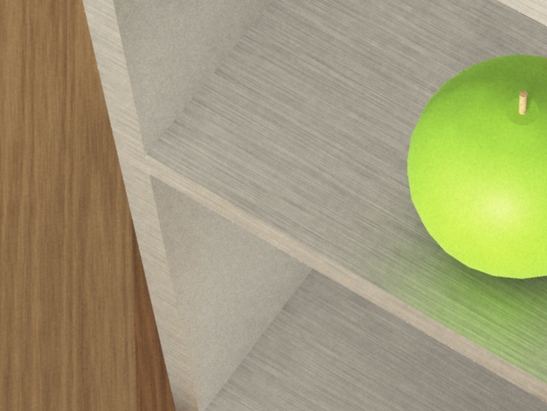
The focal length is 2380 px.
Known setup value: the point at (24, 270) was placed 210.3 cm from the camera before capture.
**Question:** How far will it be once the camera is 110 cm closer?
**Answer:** 100.3 cm.

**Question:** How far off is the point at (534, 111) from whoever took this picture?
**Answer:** 75.8 cm.

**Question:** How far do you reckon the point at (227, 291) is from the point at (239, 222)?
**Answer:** 14.6 cm.

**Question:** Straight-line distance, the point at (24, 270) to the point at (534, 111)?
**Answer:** 138.1 cm.

